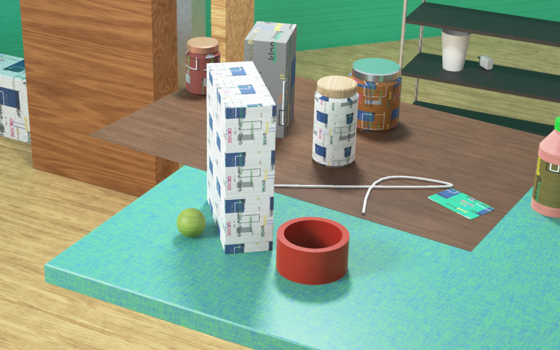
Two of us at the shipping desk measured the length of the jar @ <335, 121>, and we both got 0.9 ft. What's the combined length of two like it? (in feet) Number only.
1.8
